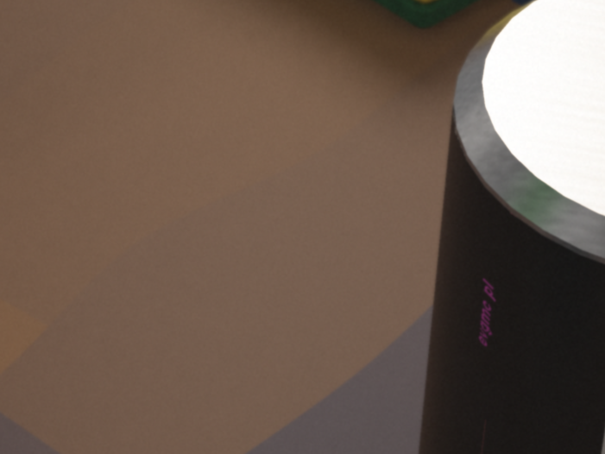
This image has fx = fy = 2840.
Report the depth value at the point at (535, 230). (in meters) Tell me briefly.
Maybe 0.403 m.

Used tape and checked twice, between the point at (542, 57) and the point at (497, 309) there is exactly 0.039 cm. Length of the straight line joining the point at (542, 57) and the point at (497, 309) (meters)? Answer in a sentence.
Roughly 0.039 m. The 0.039 cm figure must have the wrong number or unit.

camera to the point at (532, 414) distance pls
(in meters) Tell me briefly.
0.423 m from the camera.

